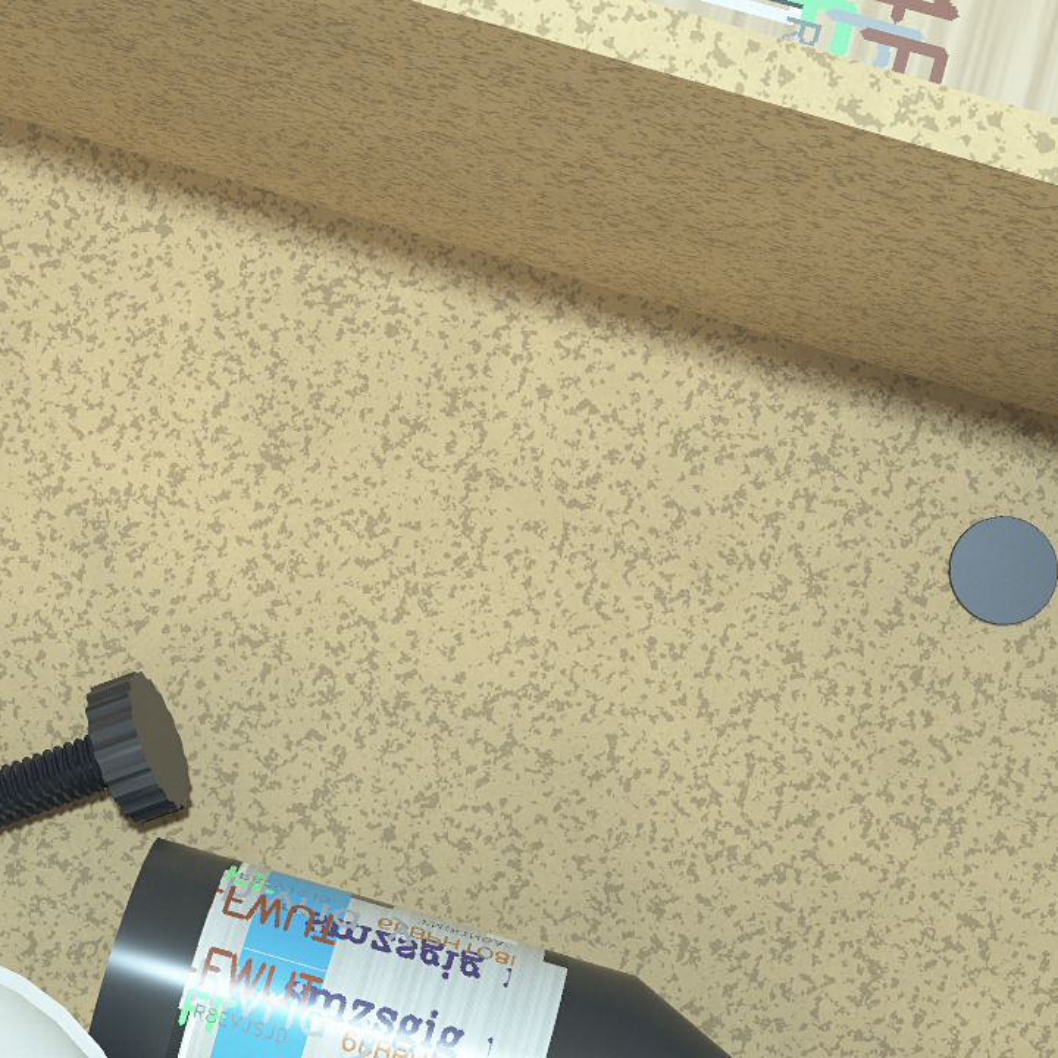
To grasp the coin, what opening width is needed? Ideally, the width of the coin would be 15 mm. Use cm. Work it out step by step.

Depth ≈ 62.0 cm
Edges: (948, 570), (1057, 570)
Apparent span = 1057 - 948 = 109 px
Focal length ≈ 3050 px
Real span = depth * apparent span / focal length = 62.0 * 109 / 3050 = 2.2 cm
